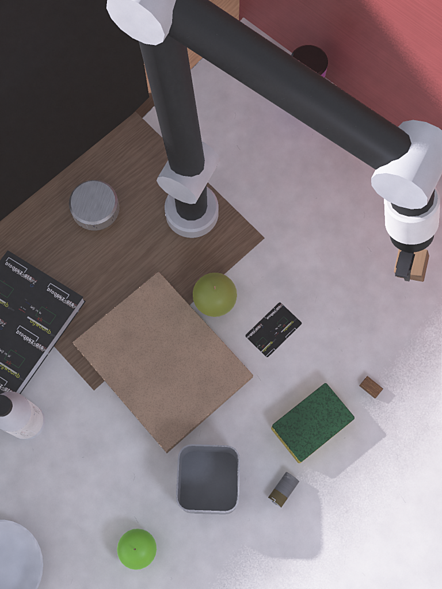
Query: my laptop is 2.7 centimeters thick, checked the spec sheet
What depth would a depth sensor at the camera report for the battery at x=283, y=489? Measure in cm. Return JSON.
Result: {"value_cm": 126.2}
